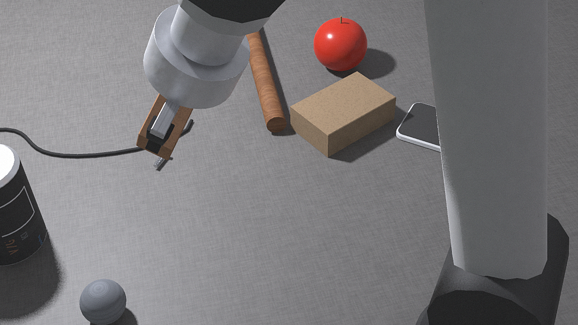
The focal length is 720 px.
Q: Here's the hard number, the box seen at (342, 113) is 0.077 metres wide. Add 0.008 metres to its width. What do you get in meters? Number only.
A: 0.085
